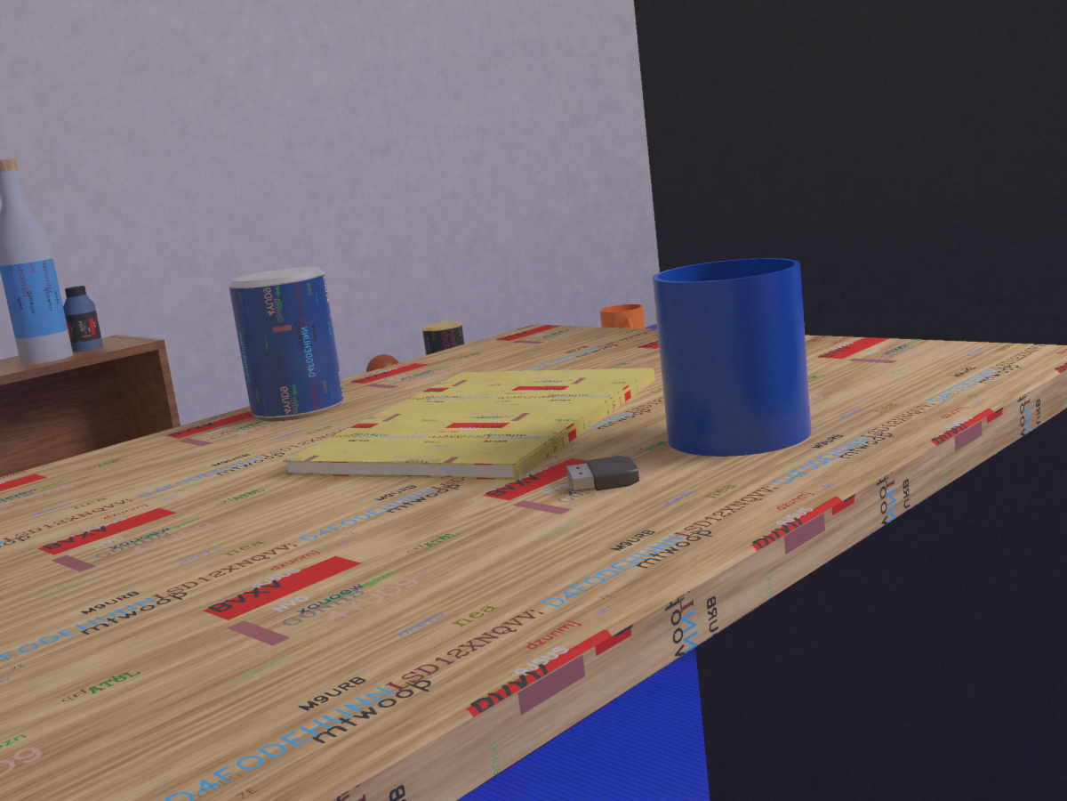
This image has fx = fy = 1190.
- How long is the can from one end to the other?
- approximately 115 mm
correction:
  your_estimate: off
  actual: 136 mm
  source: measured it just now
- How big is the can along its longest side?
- 136 mm
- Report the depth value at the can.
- approximately 1070 mm
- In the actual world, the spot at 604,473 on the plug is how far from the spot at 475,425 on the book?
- approximately 192 mm
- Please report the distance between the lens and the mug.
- approximately 796 mm
